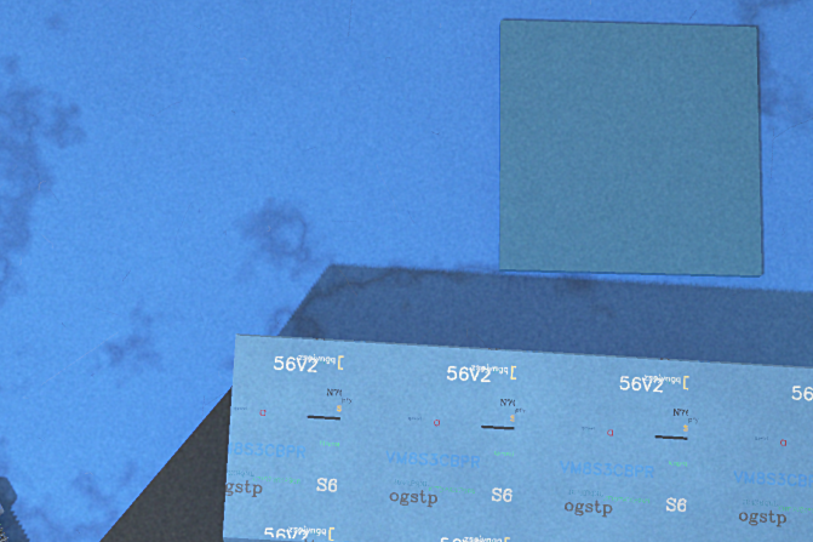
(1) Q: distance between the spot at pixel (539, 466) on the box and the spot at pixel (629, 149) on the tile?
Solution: roughly 16.1 cm
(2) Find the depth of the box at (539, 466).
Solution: roughly 55.6 cm
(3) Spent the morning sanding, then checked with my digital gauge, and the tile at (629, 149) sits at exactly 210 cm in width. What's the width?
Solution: Roughly 9.8 cm. The 210 cm figure must have the wrong number or unit.
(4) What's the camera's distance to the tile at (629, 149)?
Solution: roughly 65.1 cm
